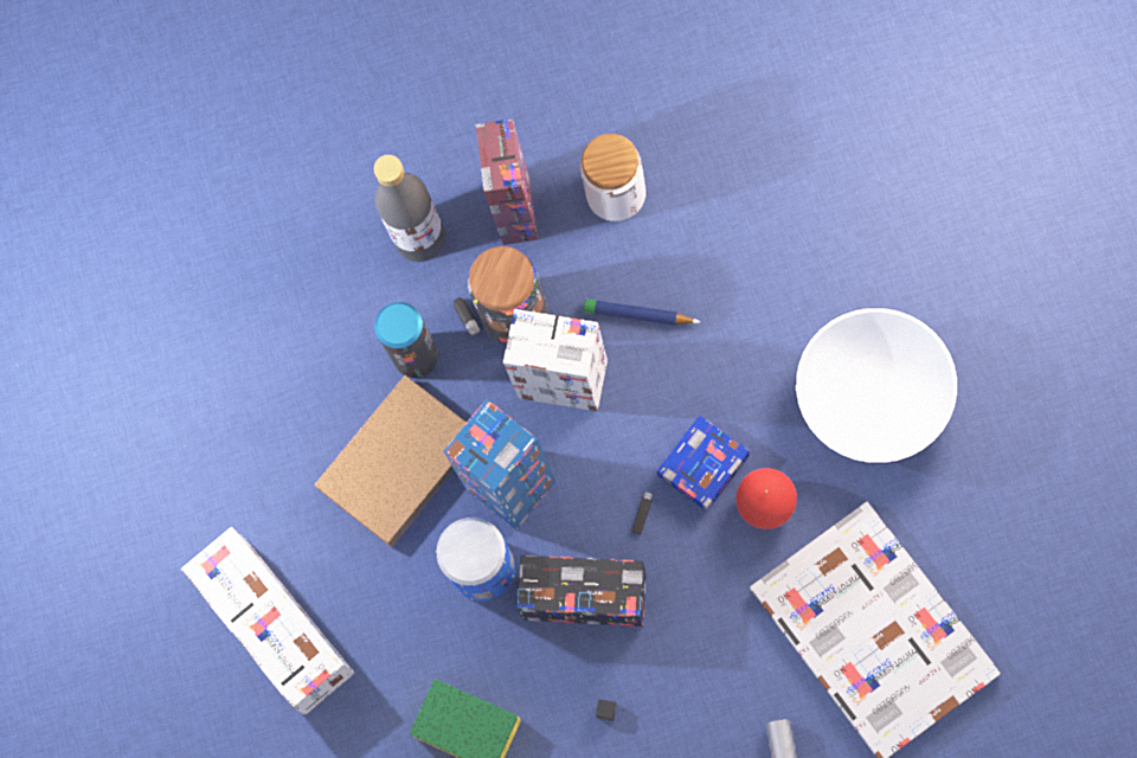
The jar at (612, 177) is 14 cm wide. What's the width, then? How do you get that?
Real size ~ 14.0 cm (given)
No estimate is needed, so the answer is 14.0 cm.
